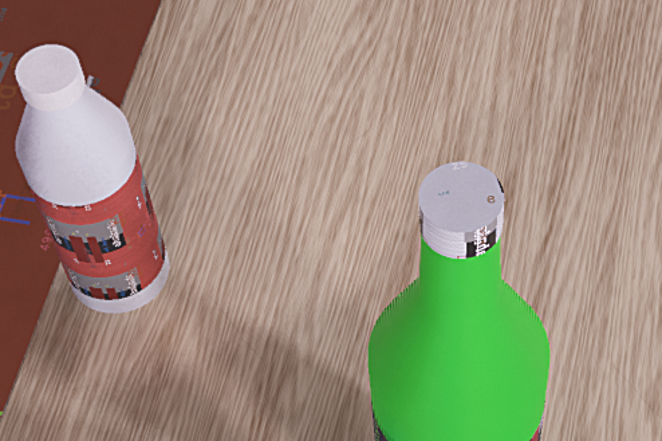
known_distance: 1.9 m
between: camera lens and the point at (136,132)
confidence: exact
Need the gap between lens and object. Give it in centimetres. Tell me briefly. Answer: The point at (136,132) is at a depth of 190 centimeters.
